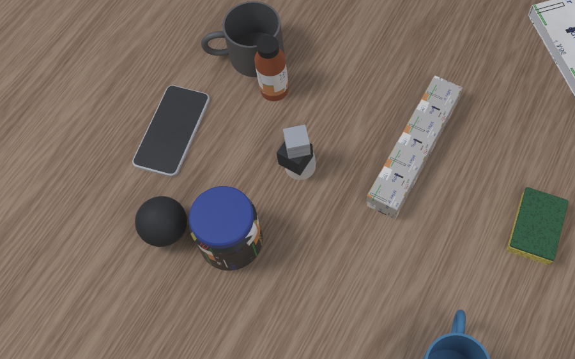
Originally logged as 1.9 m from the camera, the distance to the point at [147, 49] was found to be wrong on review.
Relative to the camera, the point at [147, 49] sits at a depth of 1.082 m.
